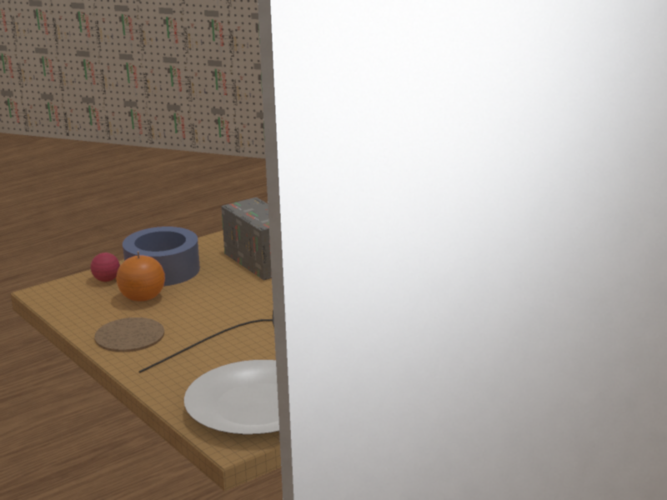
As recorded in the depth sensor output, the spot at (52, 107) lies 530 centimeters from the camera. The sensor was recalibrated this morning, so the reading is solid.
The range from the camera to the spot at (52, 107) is 530 centimeters.
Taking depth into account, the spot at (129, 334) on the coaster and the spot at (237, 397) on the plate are 23 centimeters apart.
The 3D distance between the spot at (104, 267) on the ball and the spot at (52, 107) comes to 370 centimeters.
